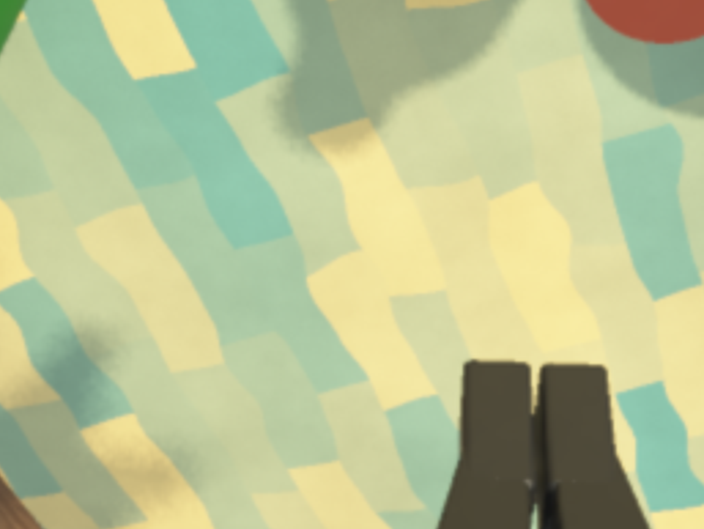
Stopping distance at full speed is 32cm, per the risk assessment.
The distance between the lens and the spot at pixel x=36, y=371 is 46cm.
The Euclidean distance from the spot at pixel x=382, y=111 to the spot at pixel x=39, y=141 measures 10cm.
